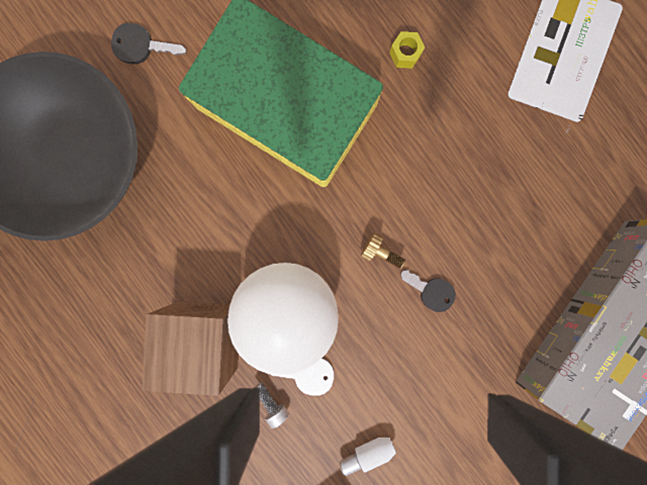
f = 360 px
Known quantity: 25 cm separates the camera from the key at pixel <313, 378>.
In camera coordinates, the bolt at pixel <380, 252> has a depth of 24 cm.
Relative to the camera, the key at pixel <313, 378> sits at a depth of 25 cm.
